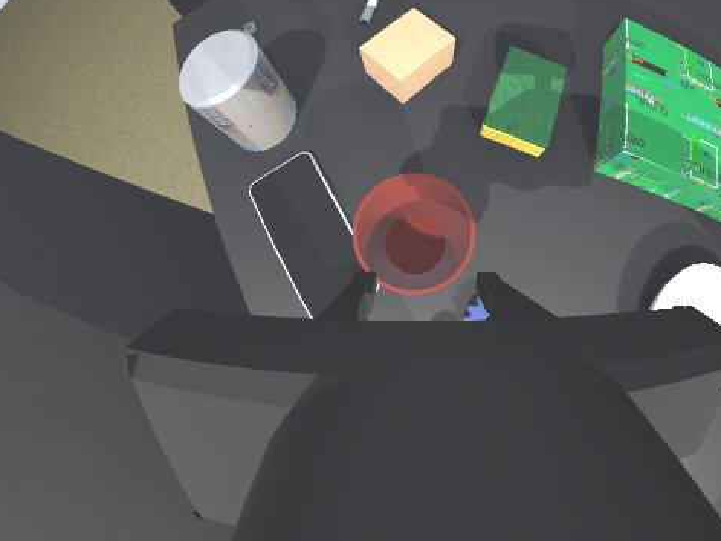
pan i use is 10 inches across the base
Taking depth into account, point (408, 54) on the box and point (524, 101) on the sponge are 4 inches apart.
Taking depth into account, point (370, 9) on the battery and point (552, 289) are 14 inches apart.
